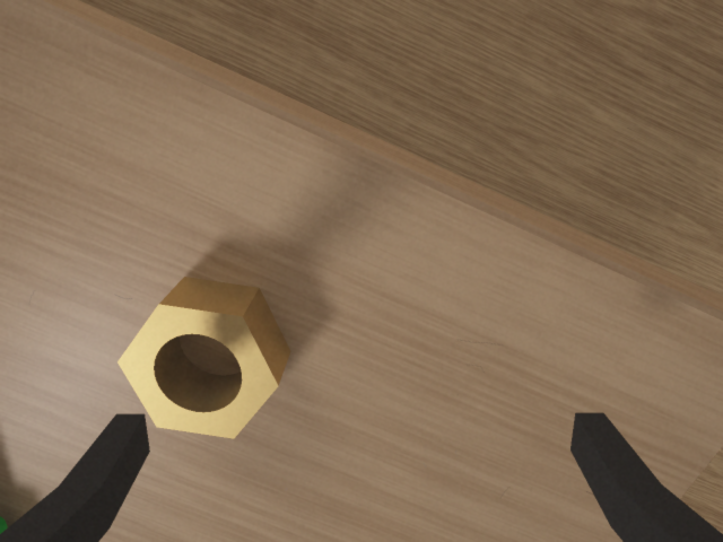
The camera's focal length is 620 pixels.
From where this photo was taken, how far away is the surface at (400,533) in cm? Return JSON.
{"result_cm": 20.8}
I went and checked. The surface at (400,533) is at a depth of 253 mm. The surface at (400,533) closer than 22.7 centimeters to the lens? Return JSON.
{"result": false}
